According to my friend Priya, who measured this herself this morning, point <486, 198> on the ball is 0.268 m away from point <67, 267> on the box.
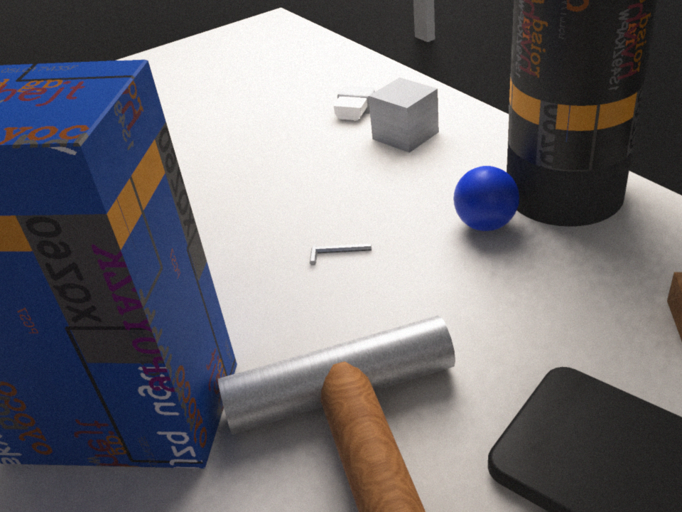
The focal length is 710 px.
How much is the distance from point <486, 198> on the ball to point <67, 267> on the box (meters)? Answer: 0.268
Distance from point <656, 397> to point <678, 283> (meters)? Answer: 0.071
